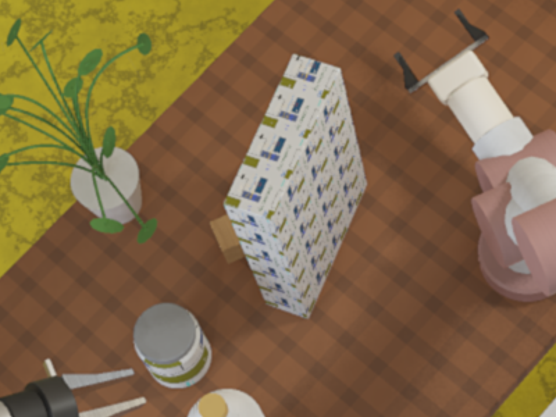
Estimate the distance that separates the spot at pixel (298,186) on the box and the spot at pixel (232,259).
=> 0.3 m
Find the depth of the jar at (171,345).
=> 2.05 m
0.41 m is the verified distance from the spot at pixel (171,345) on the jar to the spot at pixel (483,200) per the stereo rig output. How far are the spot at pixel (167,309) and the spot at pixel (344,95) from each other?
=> 0.34 m
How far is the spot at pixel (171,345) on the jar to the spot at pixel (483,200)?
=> 0.41 m
